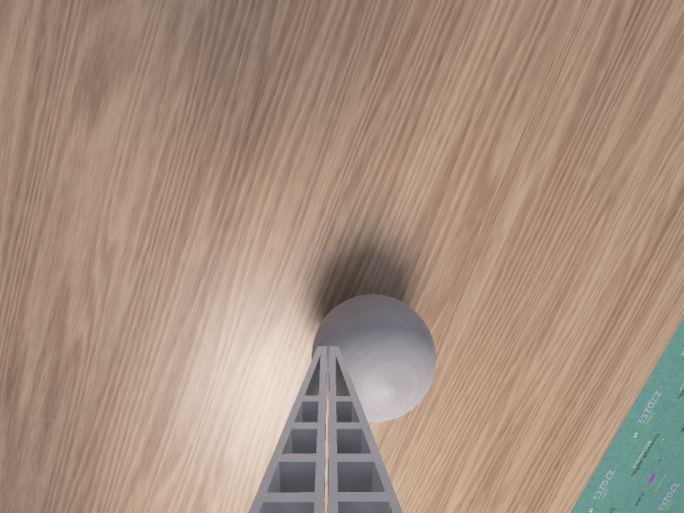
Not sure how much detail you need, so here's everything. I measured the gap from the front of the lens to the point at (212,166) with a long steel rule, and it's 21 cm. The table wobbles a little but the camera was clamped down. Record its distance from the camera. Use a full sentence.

The camera is separated from the point at (212,166) by 21 cm.

